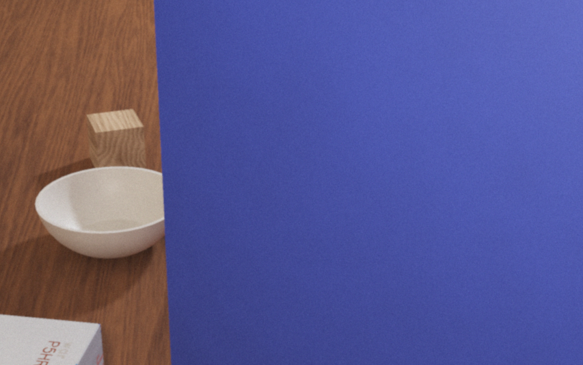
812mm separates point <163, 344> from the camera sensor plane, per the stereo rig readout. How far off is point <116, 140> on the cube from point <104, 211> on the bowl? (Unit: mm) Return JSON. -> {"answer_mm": 99}
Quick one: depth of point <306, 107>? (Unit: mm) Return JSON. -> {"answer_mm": 446}
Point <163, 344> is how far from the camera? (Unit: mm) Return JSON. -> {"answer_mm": 812}
